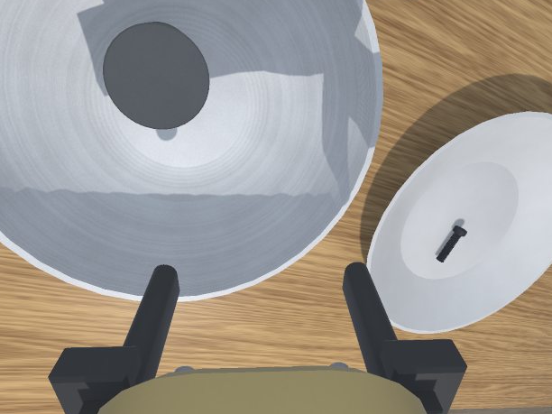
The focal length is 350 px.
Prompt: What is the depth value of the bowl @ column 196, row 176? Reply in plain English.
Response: Relative to the camera, the bowl @ column 196, row 176 sits at a depth of 18.7 centimeters.

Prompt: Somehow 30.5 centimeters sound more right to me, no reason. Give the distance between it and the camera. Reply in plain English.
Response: The scene depth at the bowl @ column 196, row 176 is 18.7 centimeters.

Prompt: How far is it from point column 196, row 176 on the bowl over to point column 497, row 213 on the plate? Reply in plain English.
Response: From point column 196, row 176 on the bowl to point column 497, row 213 on the plate it is 22.6 centimeters.

